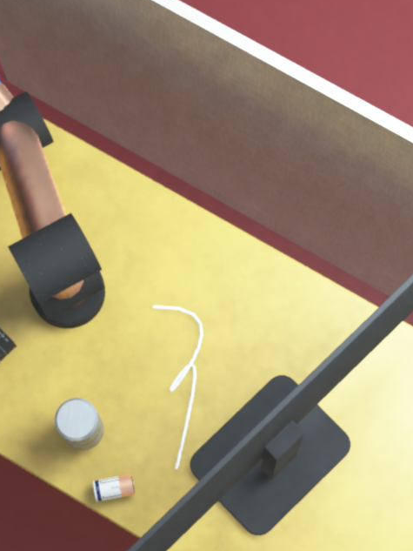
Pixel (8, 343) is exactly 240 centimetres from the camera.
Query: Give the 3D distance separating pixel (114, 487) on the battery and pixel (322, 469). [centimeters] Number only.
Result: 33
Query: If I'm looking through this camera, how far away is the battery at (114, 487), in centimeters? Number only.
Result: 235
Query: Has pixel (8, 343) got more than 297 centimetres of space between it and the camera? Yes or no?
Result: No
